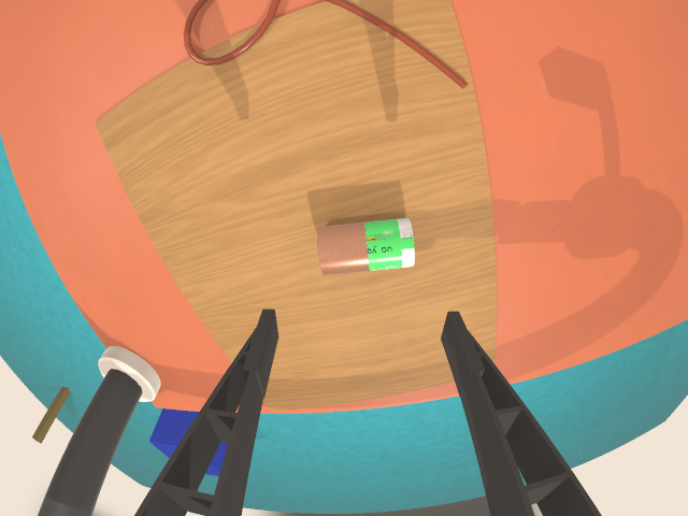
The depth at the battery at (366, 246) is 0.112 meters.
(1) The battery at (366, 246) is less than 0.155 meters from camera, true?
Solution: yes
